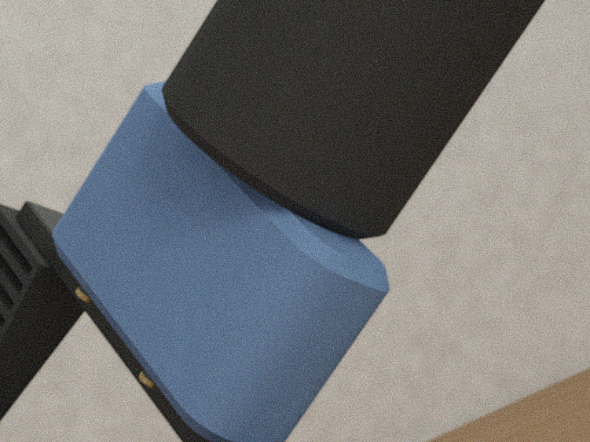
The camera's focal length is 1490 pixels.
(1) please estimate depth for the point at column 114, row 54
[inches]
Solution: roughly 134 in
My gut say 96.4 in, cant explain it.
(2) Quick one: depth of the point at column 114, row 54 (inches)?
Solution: roughly 134 in
